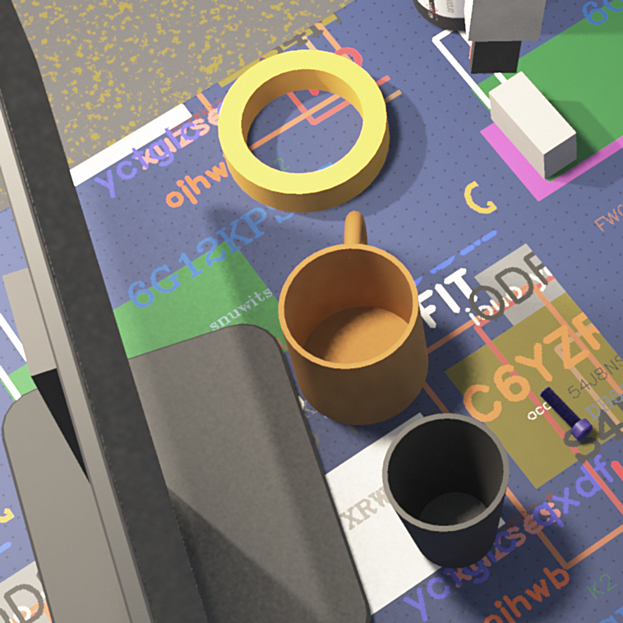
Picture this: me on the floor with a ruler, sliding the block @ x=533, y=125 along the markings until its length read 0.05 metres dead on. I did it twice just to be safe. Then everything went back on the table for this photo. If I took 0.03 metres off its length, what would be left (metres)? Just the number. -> 0.02
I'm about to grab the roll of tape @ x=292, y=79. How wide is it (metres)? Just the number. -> 0.08
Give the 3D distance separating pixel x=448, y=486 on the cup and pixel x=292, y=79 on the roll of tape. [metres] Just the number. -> 0.23
